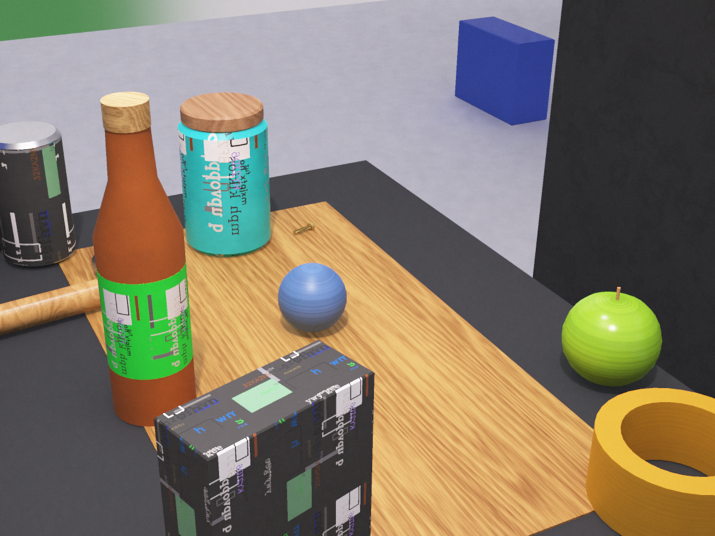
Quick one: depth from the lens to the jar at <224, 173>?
roughly 886 millimeters
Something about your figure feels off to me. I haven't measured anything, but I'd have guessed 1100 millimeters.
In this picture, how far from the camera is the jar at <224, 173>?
roughly 886 millimeters
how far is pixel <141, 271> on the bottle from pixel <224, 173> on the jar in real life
roughly 262 millimeters
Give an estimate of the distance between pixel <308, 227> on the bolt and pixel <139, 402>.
roughly 340 millimeters
